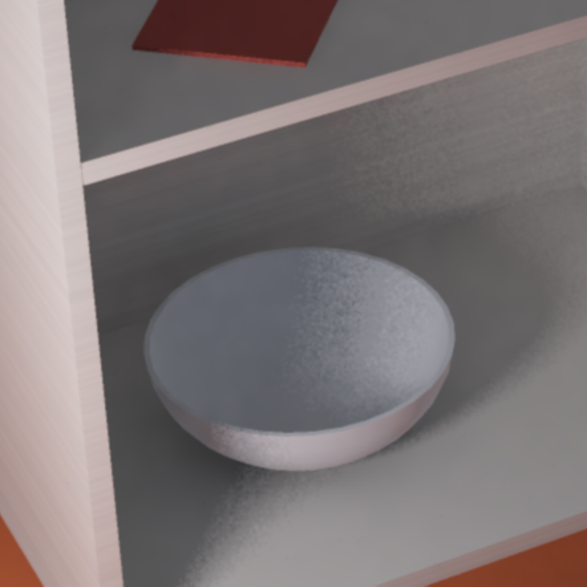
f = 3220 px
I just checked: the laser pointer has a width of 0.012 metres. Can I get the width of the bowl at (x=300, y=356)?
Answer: 0.16 metres
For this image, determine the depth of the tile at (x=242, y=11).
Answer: 1.47 metres
